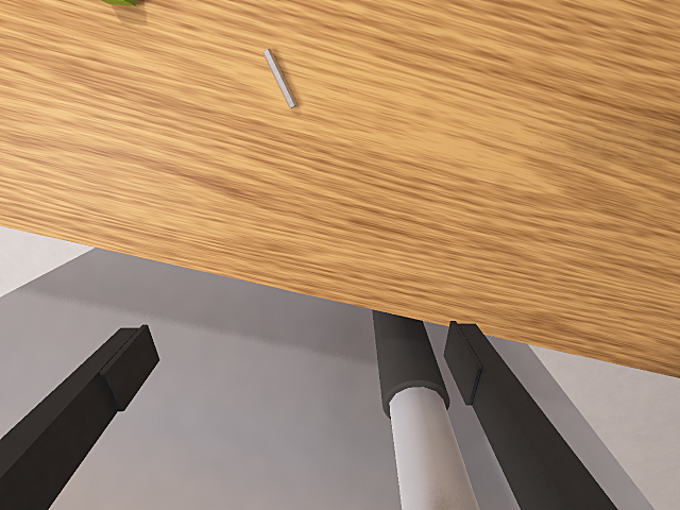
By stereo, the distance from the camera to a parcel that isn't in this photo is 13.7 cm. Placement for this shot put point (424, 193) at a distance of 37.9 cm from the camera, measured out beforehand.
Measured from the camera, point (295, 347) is 87 cm away.
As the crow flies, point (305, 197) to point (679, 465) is 344.7 cm.
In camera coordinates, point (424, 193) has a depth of 37.9 cm.
